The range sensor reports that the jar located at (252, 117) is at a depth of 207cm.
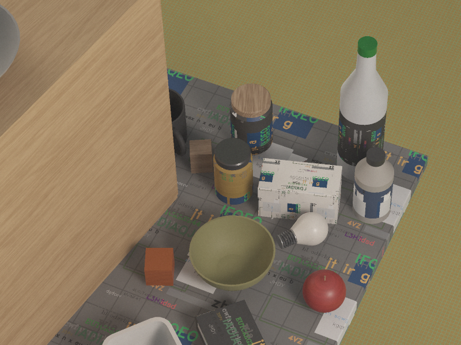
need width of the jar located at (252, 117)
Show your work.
Distance from the camera ≈ 207.0 cm (from the question)
Endpoints: (230, 119), (272, 119)
Span in the image = 272 - 230 = 42 px
Focal length ≈ 1470 px
Real span = distance from the camera * span in the image / focal length = 207.0 * 42 / 1470 = 5.9 cm
